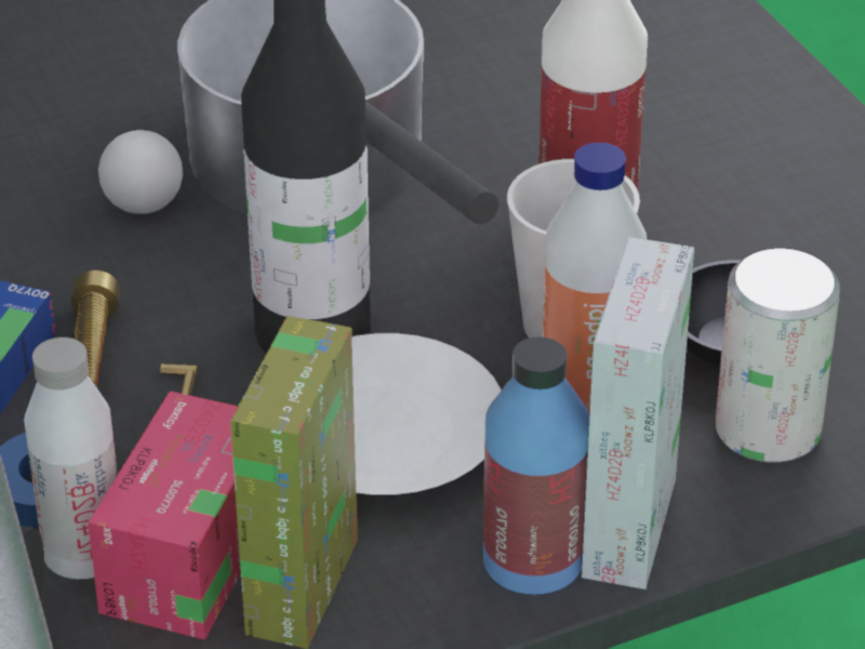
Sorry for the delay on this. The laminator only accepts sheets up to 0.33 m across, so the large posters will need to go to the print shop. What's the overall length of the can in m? The true length of the can, not its pixel size, is 0.13 m.
